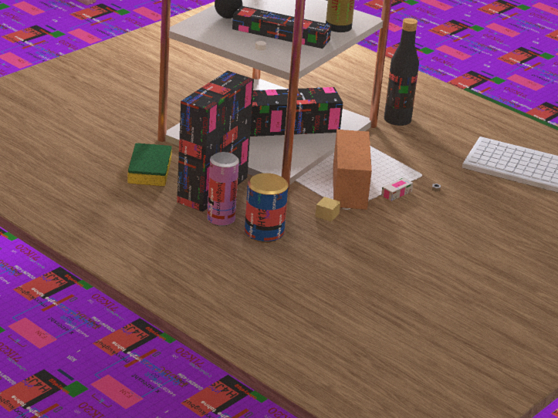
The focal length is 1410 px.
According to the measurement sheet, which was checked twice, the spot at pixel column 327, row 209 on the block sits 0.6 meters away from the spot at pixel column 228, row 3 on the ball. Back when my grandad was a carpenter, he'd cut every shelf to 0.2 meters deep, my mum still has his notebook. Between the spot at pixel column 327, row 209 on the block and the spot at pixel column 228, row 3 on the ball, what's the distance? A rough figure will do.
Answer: 0.6 meters
